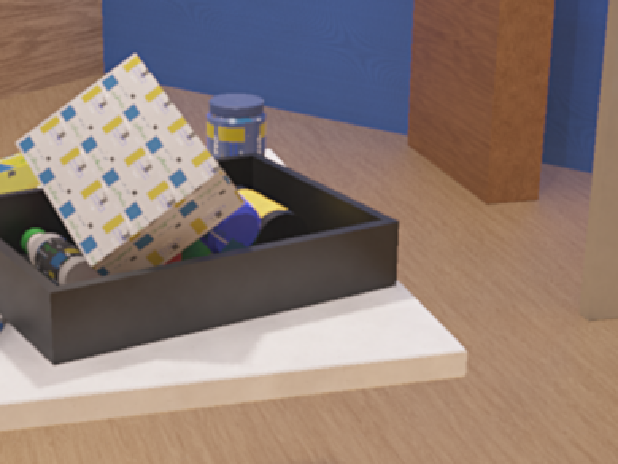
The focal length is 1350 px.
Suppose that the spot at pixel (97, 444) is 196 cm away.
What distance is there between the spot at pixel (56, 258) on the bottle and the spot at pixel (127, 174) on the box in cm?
Straight line: 11 cm.
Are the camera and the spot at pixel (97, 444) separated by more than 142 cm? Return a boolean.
True
